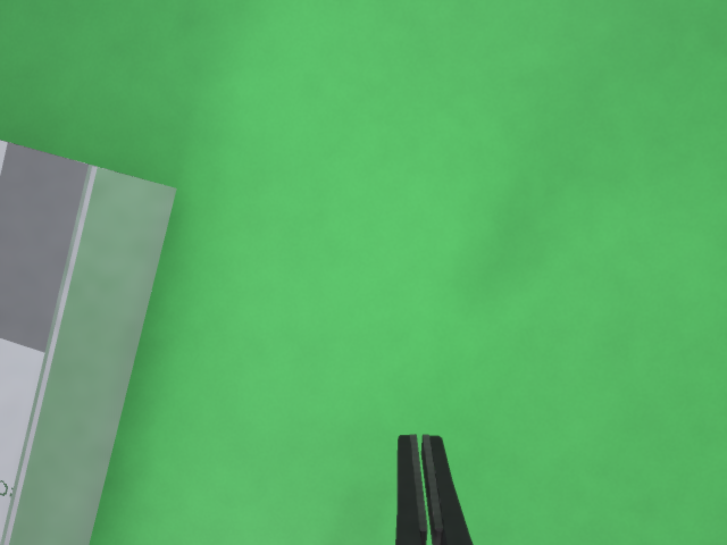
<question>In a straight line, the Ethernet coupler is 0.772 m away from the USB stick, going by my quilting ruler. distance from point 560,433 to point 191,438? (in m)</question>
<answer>Approx. 0.086 m</answer>
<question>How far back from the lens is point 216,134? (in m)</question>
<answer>Approx. 0.115 m</answer>
